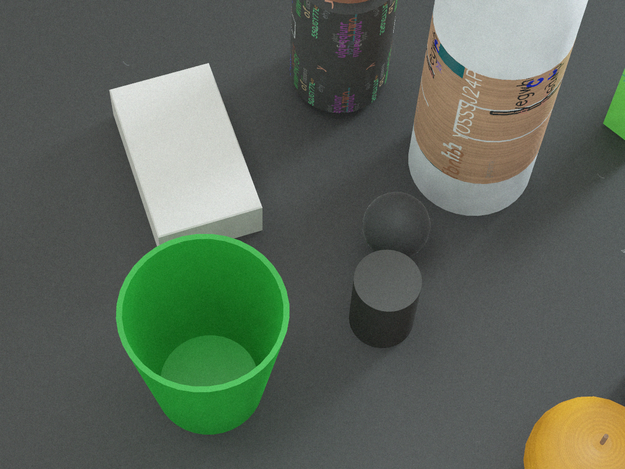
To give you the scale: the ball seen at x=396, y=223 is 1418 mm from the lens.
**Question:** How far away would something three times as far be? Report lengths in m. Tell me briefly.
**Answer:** It works out to 4.254 meters.

